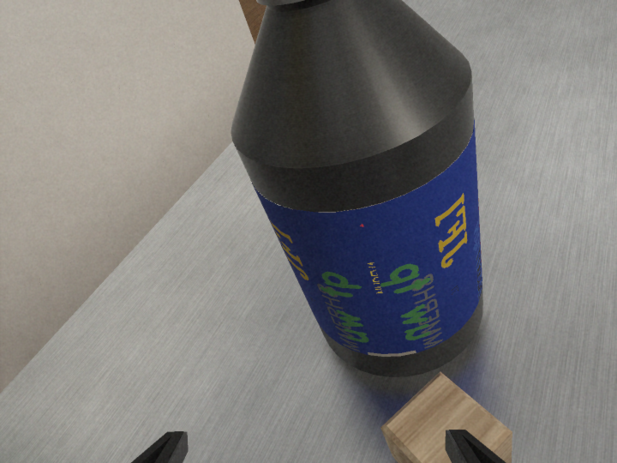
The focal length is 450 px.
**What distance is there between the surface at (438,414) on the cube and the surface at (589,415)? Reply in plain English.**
approx 53 millimetres

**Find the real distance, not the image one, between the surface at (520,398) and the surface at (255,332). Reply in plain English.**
Roughly 110 millimetres in a straight line.

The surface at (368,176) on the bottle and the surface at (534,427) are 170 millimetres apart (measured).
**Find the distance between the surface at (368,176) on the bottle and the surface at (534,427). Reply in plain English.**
The answer is 170 millimetres.

